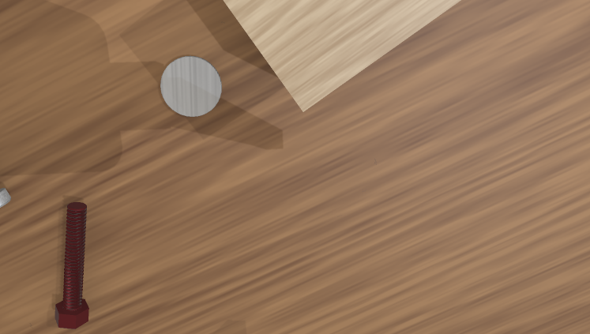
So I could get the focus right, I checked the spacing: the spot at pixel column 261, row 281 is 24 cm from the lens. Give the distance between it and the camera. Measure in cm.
In camera coordinates, the spot at pixel column 261, row 281 has a depth of 24 cm.
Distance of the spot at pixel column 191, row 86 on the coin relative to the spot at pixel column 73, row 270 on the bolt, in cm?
Measured point to point, the spot at pixel column 73, row 270 on the bolt and the spot at pixel column 191, row 86 on the coin are 9 cm apart.
